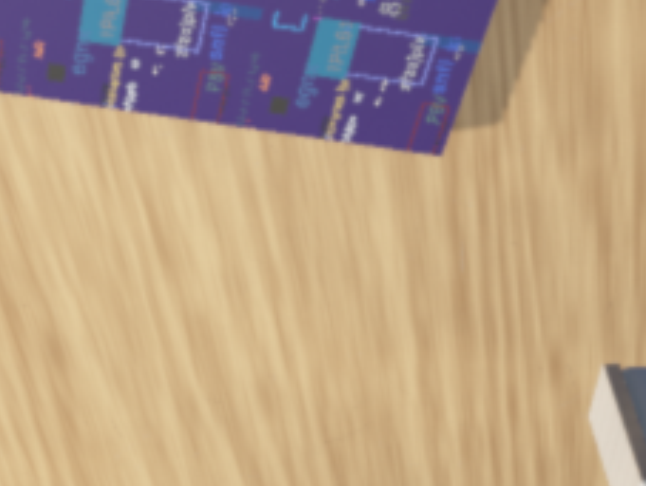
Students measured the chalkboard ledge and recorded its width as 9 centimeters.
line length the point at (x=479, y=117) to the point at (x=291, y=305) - 8.9 centimeters
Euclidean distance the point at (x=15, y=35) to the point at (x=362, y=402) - 18.5 centimeters
